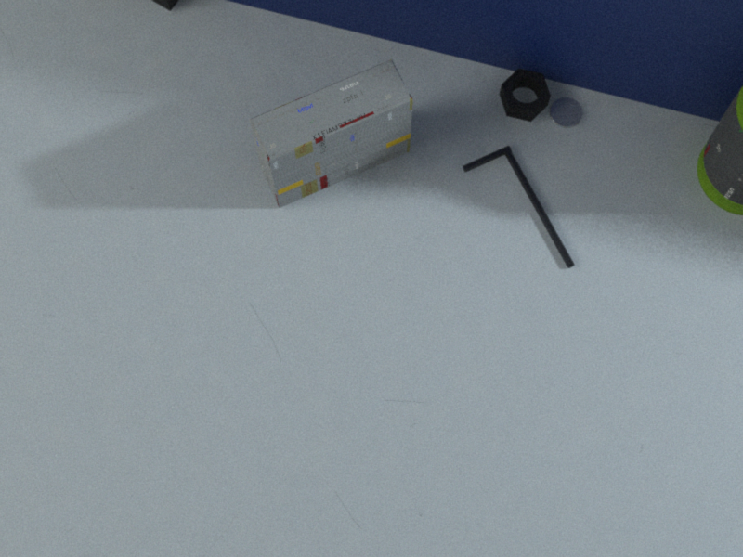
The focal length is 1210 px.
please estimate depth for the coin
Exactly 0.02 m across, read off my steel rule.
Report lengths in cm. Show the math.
Real span = 2.0 cm (from the question)
Opposite edges: (550, 112), (582, 112)
Span in pixels = 582 − 550 = 32 px
Depth = focal length × real span / span in pixels = 1210 × 2.0 / 32 = 75.6 cm
